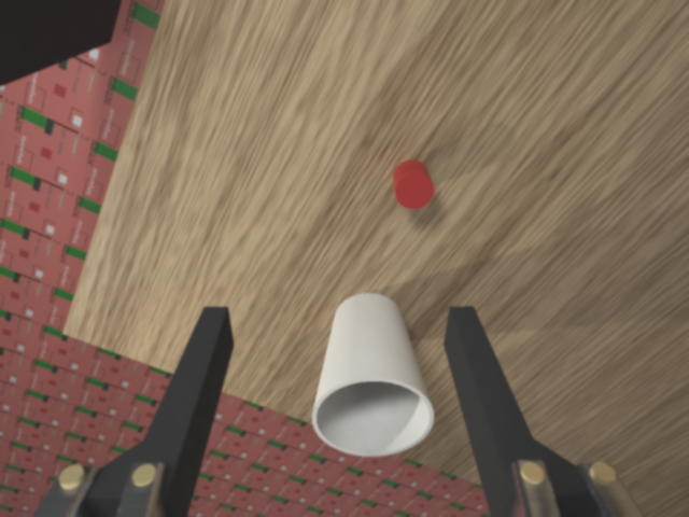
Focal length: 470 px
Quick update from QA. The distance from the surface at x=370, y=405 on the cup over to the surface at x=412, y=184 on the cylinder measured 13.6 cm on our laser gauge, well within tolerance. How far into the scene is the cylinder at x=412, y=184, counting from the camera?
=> 23.7 cm.
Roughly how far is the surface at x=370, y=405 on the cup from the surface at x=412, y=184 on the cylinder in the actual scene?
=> 13.6 cm.
